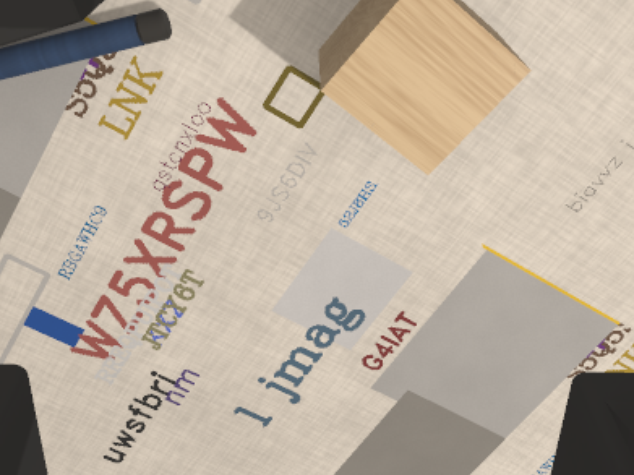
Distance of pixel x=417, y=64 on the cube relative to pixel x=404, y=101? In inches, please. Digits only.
0.4
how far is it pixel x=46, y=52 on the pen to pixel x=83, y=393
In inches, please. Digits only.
5.9
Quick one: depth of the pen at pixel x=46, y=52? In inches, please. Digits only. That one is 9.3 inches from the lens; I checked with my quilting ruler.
9.3
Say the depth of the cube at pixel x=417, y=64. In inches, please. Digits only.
8.2
